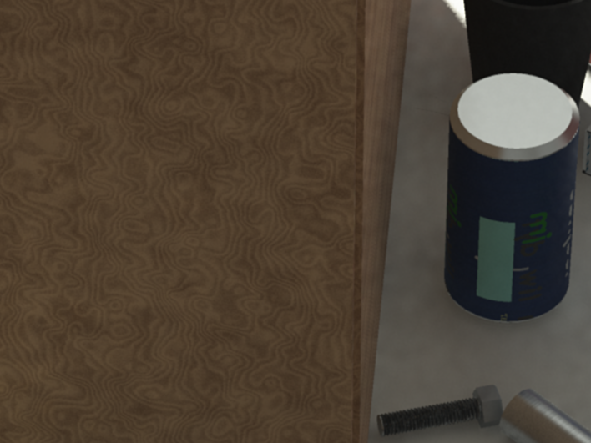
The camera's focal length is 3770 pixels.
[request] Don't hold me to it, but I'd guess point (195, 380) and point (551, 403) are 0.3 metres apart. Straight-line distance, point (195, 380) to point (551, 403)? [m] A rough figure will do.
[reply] 0.2 metres.
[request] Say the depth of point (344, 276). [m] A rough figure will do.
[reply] 1.7 metres.
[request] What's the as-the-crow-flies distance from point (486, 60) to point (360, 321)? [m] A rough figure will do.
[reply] 0.3 metres.
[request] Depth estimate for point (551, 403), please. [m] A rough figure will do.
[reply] 1.9 metres.
